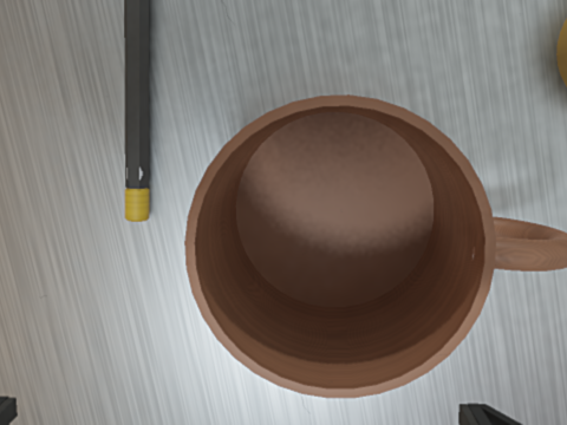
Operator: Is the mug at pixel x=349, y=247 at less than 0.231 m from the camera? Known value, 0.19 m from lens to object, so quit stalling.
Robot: Yes
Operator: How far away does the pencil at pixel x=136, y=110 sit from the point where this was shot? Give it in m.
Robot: 0.184 m
